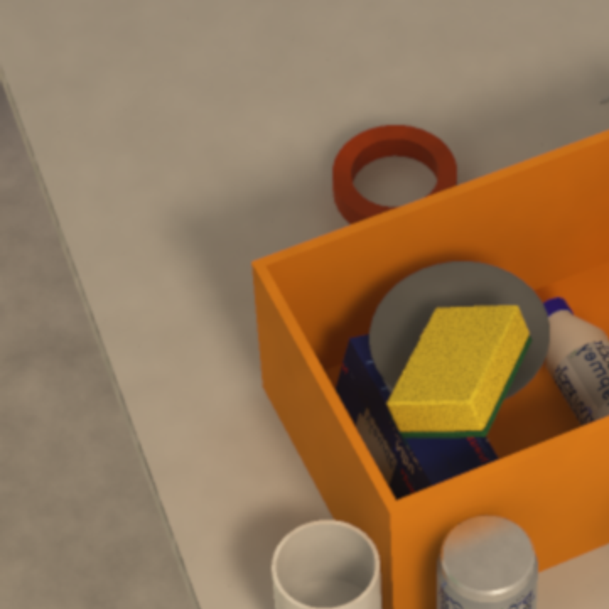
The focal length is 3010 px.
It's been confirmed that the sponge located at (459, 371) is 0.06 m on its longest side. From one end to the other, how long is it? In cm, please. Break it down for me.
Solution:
Real size ≈ 6.0 cm (given)
No estimate is needed, so the answer is 6.0 cm.
